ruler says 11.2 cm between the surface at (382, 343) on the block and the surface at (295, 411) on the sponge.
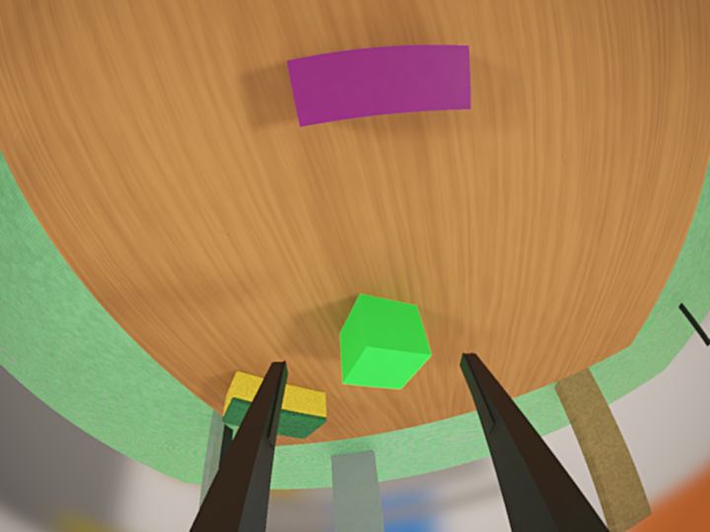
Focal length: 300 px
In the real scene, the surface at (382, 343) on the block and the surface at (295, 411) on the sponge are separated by 11.2 cm, point to point.
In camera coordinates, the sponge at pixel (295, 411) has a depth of 20.7 cm.
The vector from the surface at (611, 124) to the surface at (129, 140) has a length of 23.7 cm.
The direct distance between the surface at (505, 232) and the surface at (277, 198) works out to 11.6 cm.
